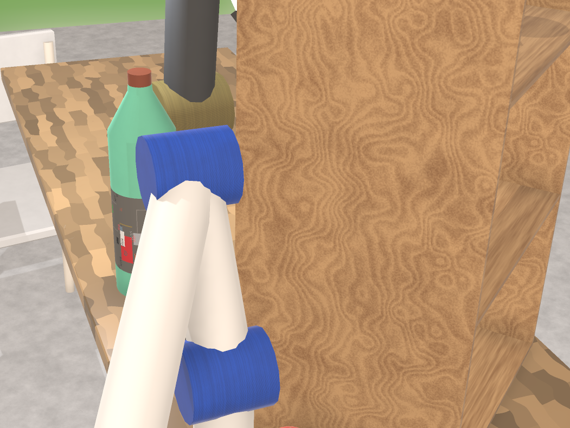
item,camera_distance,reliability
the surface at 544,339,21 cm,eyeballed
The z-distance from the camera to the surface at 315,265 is 91 cm.
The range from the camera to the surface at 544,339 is 281.9 cm.
